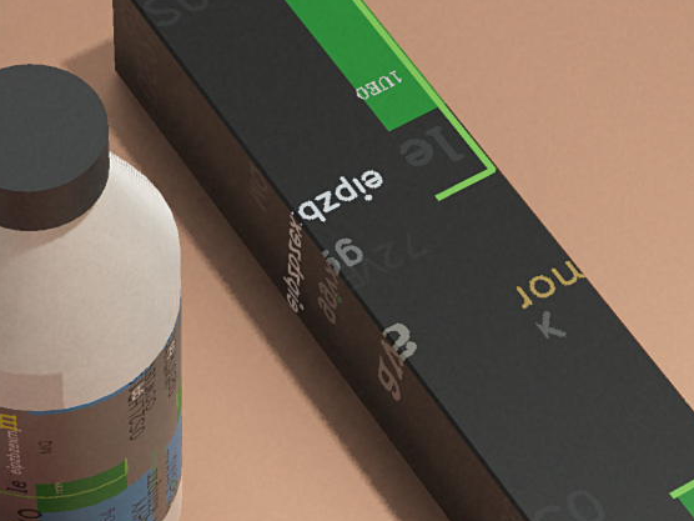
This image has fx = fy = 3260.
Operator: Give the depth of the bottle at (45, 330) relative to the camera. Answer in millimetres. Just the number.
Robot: 631
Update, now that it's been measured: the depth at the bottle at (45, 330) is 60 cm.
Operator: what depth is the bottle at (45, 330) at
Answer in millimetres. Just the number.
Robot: 600
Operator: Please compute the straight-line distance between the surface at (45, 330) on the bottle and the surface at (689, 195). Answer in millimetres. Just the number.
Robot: 200
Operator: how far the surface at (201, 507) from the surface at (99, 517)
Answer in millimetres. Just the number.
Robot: 46
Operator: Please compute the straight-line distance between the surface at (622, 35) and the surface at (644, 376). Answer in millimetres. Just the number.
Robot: 123
